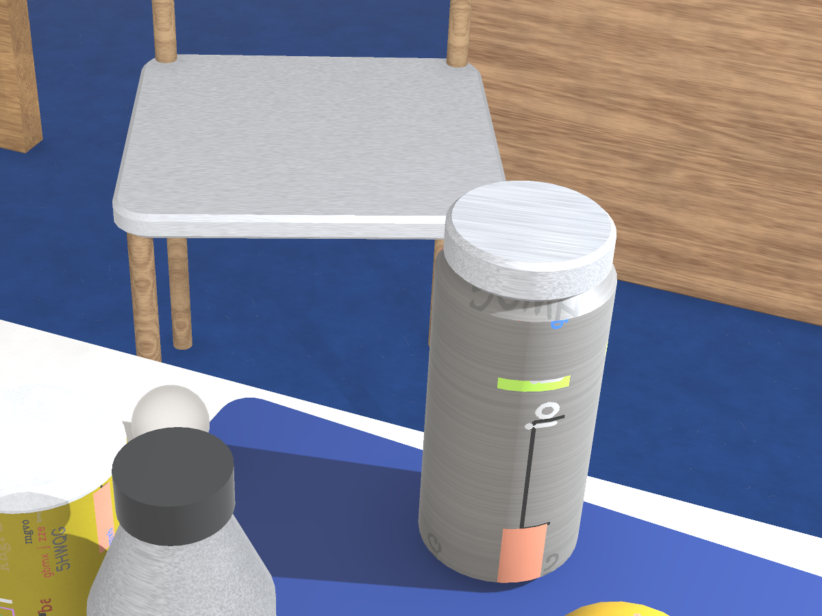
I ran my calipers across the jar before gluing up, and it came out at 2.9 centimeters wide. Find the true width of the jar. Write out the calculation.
True size = 2.9 cm (your figure)
There's nothing to calculate: the width is 2.9 cm.
